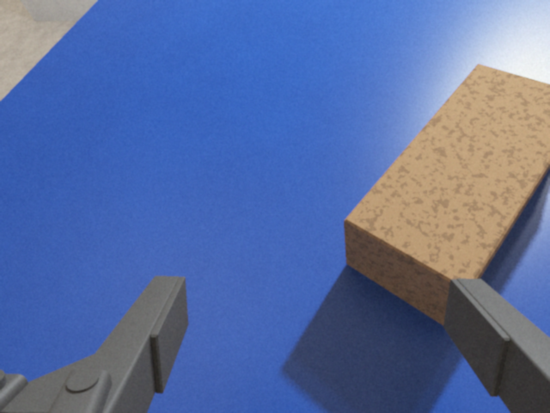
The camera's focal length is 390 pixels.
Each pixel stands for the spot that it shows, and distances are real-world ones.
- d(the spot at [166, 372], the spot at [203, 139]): 16 centimeters
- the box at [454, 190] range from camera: 14 centimeters
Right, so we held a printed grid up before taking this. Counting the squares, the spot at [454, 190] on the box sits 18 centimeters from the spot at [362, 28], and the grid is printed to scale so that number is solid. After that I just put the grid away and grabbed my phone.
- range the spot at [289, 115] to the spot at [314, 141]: 3 centimeters
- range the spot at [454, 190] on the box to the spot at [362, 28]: 18 centimeters
